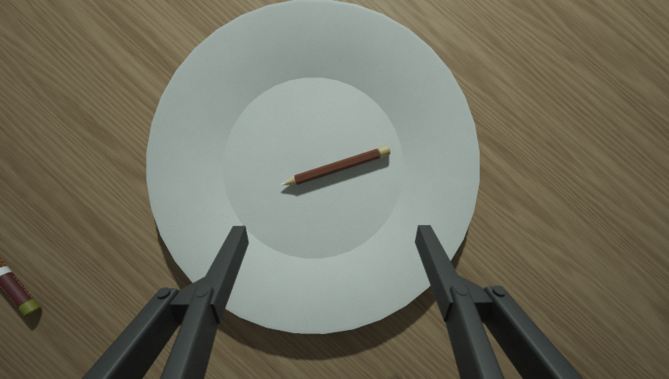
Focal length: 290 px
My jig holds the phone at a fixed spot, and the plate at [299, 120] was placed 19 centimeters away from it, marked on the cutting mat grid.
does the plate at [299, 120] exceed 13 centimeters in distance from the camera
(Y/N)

Y

